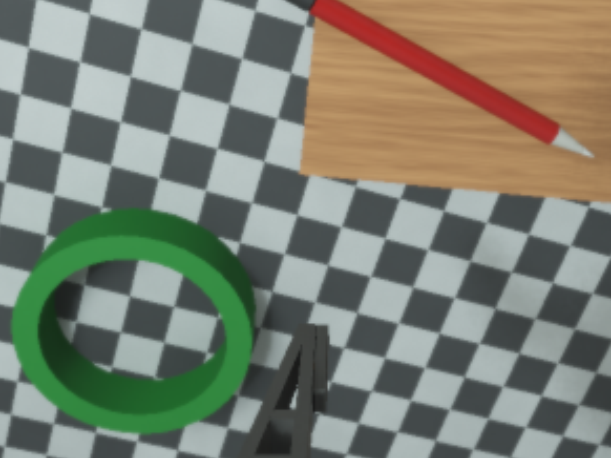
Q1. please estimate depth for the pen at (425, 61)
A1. 315 mm.

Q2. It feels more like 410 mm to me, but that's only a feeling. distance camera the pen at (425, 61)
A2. 315 mm.

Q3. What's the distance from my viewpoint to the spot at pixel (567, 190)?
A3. 348 mm.

